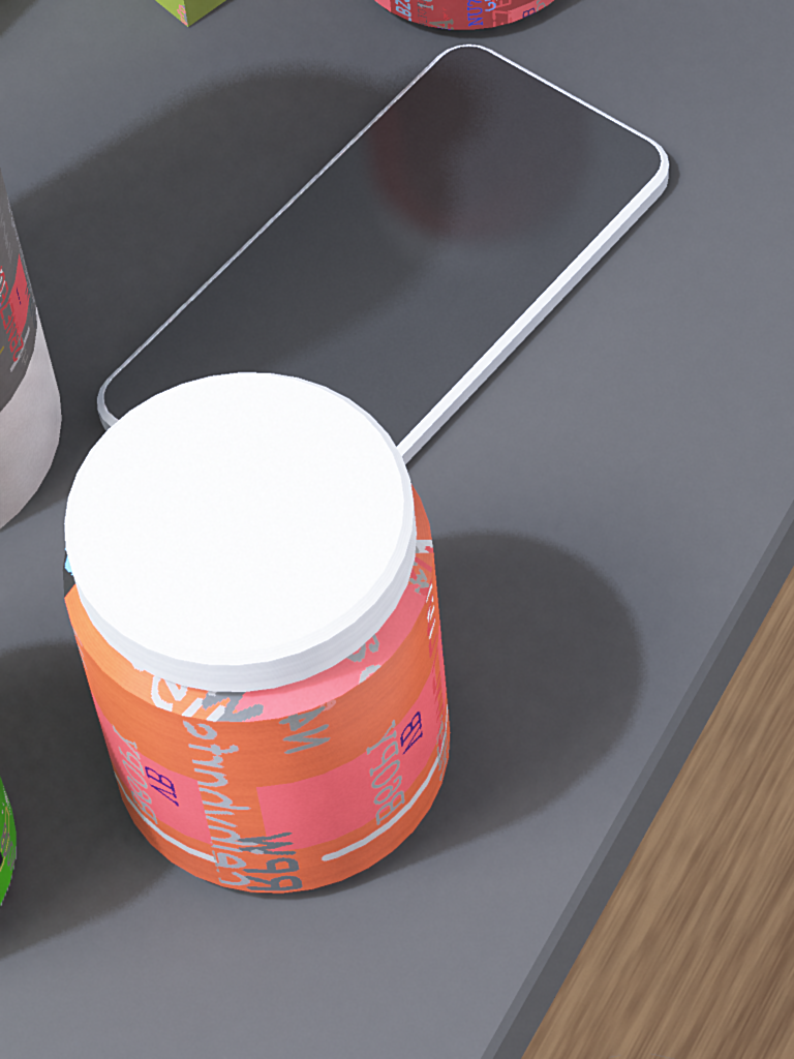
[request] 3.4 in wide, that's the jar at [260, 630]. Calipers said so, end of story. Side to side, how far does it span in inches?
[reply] 3.4 in
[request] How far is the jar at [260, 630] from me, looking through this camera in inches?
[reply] 27 in
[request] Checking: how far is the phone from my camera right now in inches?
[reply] 34.7 in
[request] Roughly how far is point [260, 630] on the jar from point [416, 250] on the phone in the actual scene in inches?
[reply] 8.8 in
